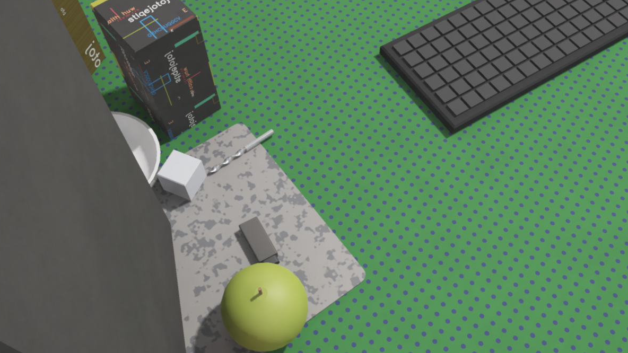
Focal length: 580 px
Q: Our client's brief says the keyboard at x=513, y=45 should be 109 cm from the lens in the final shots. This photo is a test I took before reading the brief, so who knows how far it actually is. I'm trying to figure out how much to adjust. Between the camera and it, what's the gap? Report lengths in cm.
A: 63
